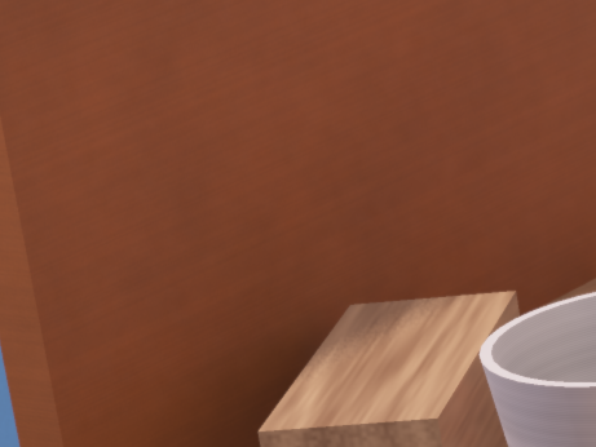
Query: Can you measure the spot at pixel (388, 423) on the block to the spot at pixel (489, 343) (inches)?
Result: 4.7 inches
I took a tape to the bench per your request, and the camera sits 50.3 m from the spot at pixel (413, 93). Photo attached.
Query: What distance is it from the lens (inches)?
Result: 50.3 m can't be right. It looks like about 50.3 inches.
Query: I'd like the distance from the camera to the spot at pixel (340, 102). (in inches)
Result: 49.3 inches
